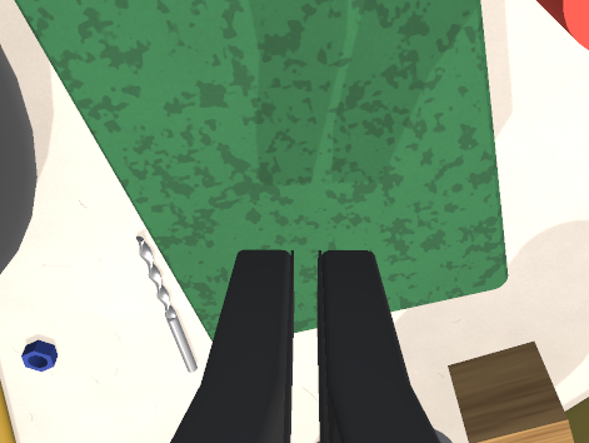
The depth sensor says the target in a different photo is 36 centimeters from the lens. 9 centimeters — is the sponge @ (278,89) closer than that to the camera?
No

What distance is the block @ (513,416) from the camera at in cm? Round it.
20

